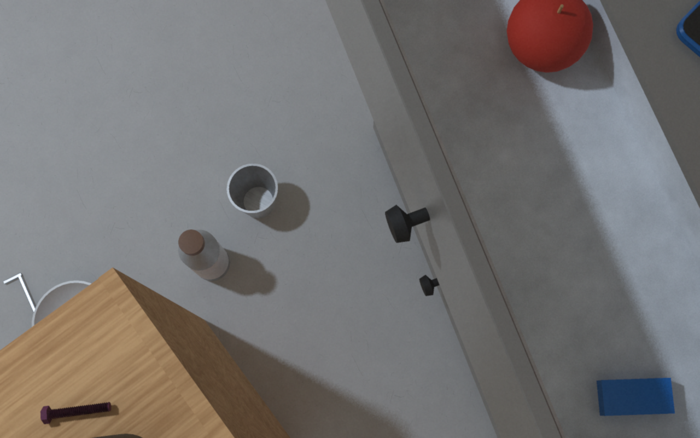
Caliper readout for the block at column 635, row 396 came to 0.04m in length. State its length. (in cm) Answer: 4 cm
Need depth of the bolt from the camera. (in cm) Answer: about 48.7 cm
